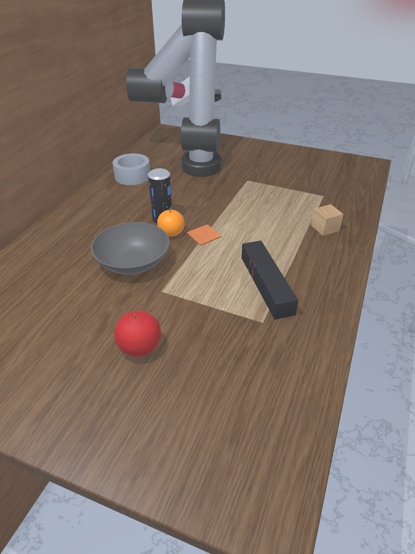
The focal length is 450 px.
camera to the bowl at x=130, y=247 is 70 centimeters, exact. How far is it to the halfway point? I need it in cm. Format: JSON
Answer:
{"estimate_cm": 35}
